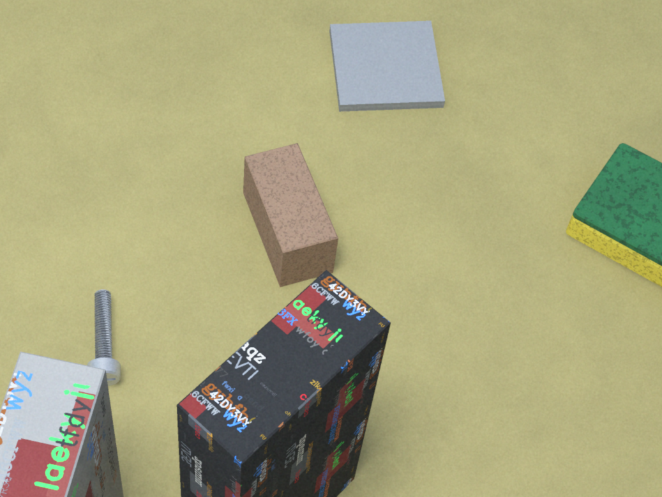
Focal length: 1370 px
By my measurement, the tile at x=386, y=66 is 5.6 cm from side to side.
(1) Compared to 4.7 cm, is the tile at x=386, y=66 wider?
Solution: Yes.
